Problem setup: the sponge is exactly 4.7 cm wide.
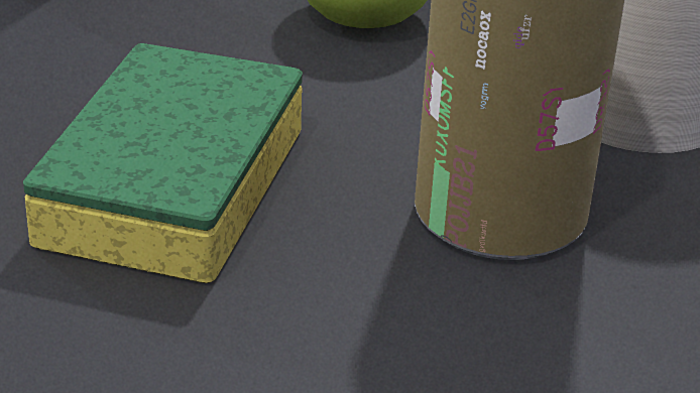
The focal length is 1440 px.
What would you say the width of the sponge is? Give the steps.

True size ≈ 4.7 cm (as stated)
So the width is 4.7 cm.
